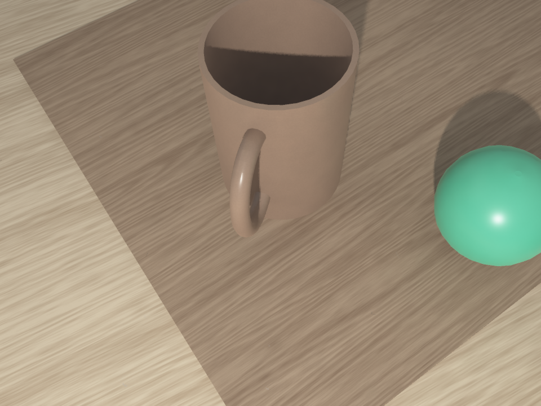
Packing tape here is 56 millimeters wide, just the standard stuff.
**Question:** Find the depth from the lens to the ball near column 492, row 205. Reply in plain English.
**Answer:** The depth at the ball near column 492, row 205 is 271 millimeters.

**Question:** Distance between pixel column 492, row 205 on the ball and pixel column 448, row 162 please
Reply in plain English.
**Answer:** In the real scene, pixel column 492, row 205 on the ball and pixel column 448, row 162 are separated by 89 millimeters, point to point.

